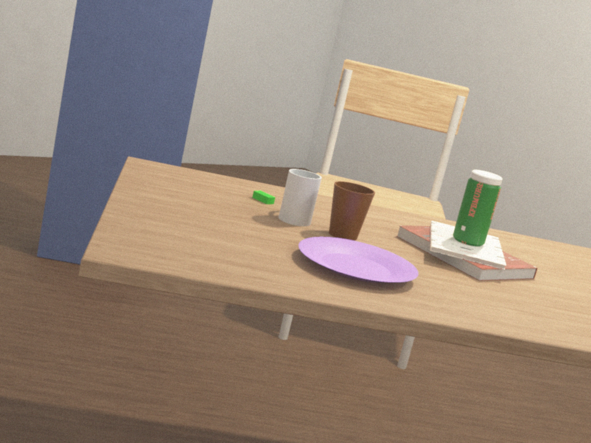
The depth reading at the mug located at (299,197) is 184 cm.
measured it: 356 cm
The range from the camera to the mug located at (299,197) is 356 cm.
